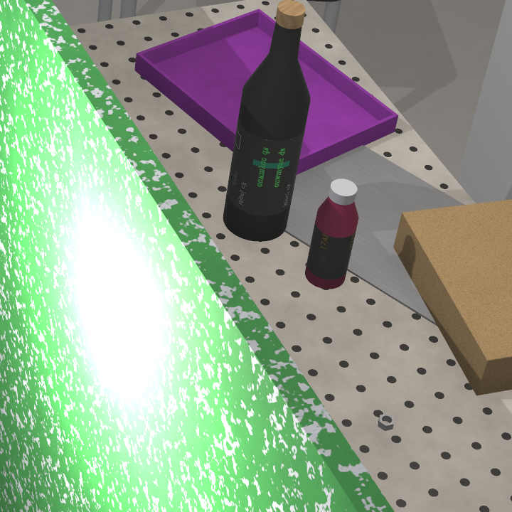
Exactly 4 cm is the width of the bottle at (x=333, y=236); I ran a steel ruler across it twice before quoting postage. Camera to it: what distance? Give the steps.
Actual span ≈ 4.0 cm (from the question)
Edges: (314, 229), (353, 238)
Span in the image = √((353 − 314)² + (238 − 229)²) = 40 px
Focal length ≈ 1650 px
Depth = focal length × actual span ÷ span in the image = 1650 × 4.0 ÷ 40 = 165.0 cm
